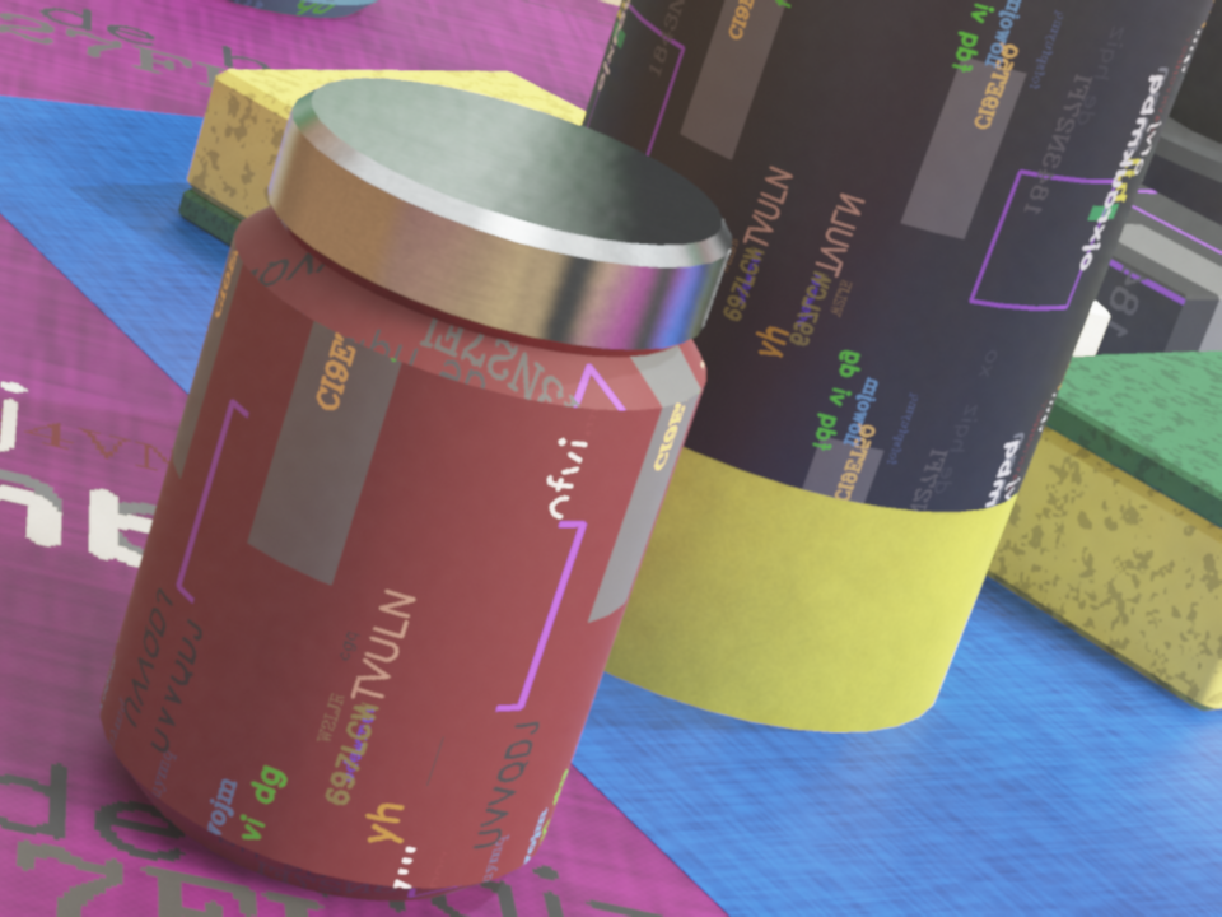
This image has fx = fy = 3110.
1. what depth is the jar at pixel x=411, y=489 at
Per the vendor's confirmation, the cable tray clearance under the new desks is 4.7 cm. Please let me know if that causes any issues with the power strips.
37.7 cm
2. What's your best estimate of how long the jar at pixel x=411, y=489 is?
10.7 cm
